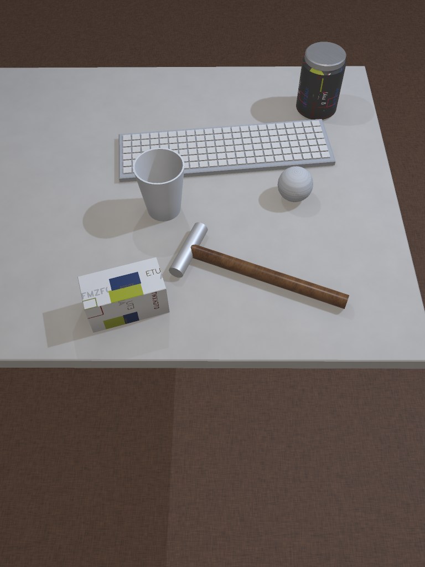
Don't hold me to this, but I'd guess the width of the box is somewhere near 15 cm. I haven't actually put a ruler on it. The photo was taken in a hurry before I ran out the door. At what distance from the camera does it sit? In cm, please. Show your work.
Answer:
True size: about 12.9 cm
Edge pixels: (83, 305), (164, 284)
Size in the image = sqrt((164 - 83)^2 + (305 - 284)^2) = 84 px
Focal length: about 540 px
Depth = focal length * true size / size in the image = 540 * 12.9 / 84 = 82.9 cm
